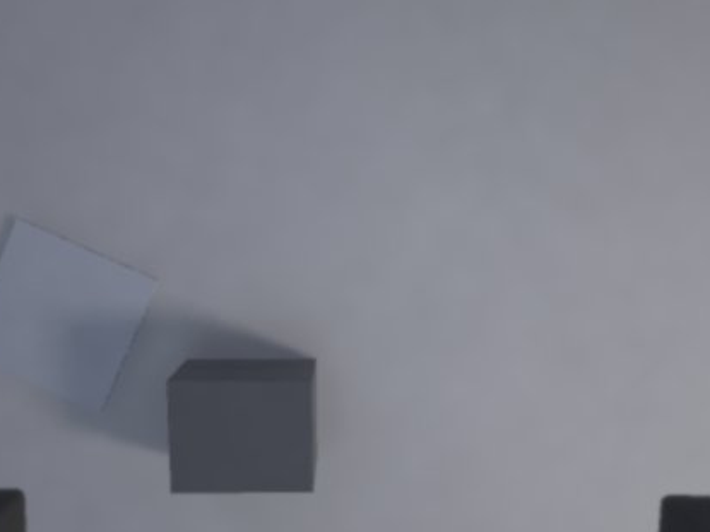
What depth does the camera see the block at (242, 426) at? 27.3 centimeters
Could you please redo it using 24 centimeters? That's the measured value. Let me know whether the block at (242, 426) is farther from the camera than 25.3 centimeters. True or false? false
